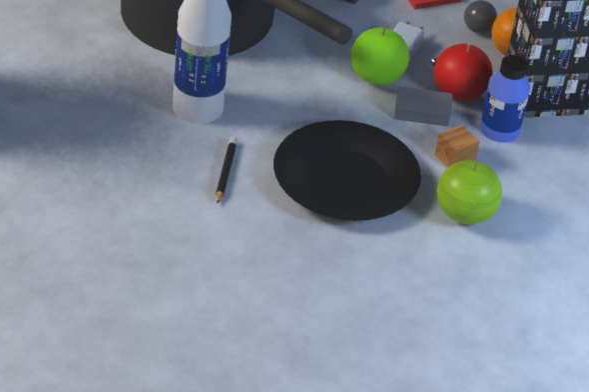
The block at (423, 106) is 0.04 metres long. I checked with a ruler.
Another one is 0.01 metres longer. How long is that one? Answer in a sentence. Going by the figure you gave, it's 0.05 metres.
